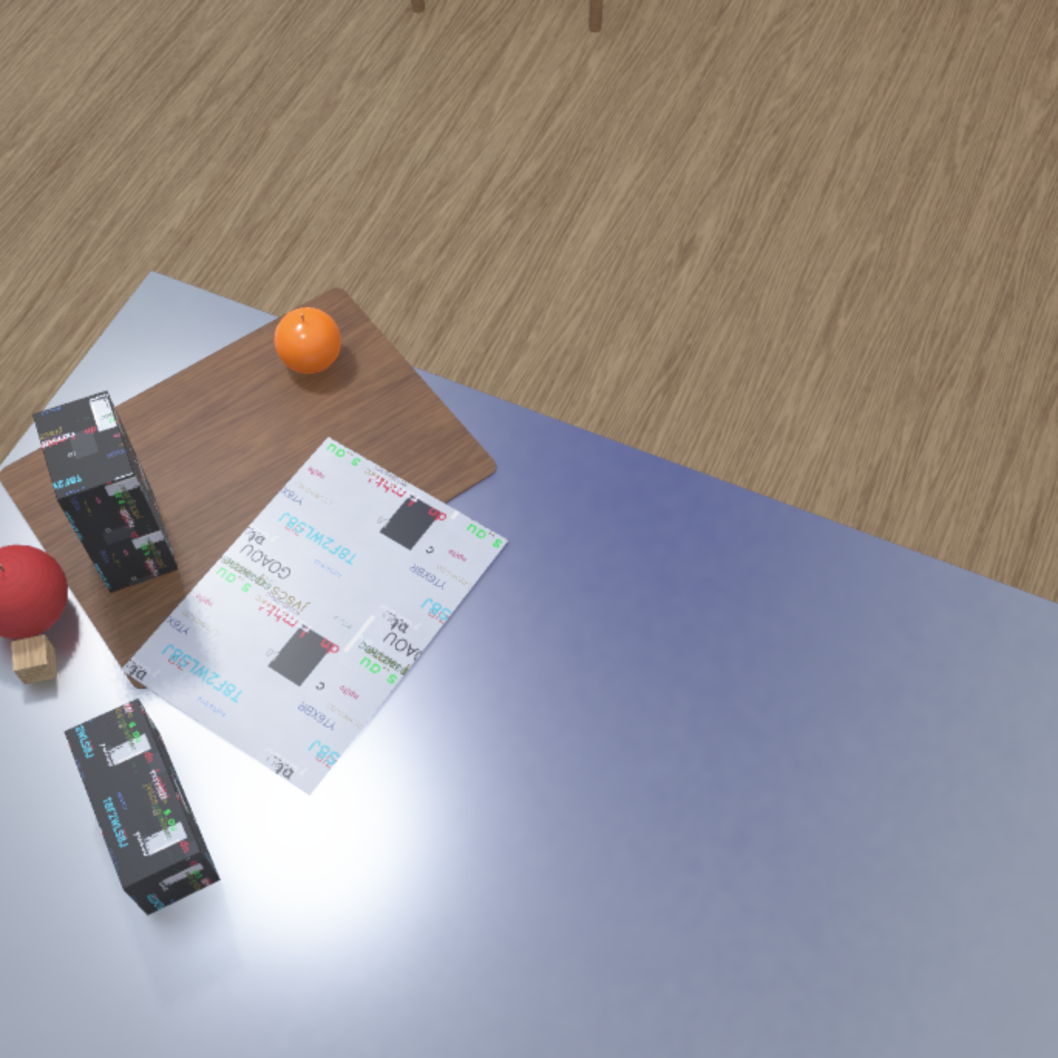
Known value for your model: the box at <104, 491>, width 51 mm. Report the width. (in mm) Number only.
51

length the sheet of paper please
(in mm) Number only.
211

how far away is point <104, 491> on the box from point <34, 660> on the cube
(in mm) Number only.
125

